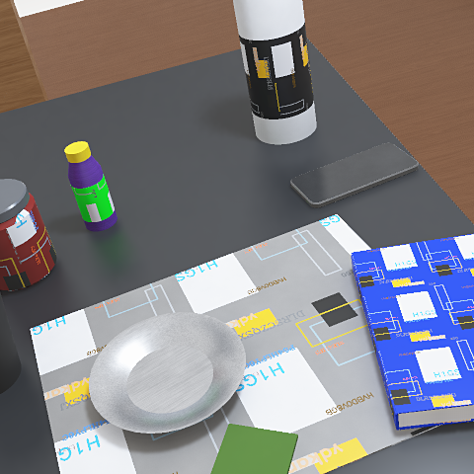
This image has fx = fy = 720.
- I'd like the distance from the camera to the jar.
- Depth: 815 millimeters.
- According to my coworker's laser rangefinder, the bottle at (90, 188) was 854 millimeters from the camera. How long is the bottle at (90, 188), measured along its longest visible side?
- 114 millimeters.
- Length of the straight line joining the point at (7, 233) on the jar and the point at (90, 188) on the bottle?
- Straight line: 123 millimeters.
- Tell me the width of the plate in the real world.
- 145 millimeters wide.
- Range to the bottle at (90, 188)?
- Based on your figure, 854 millimeters.
